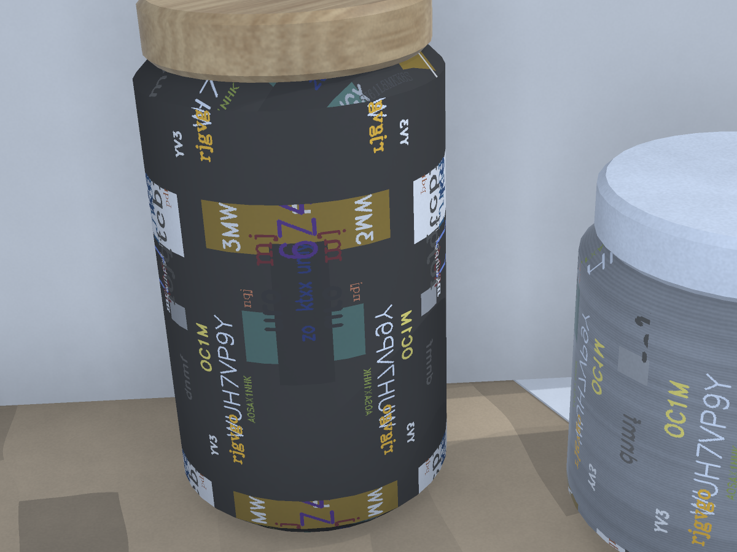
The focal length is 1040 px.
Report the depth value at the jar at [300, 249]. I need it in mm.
241
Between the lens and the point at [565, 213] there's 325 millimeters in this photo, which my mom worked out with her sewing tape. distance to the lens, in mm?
325
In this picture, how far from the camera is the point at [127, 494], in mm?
302
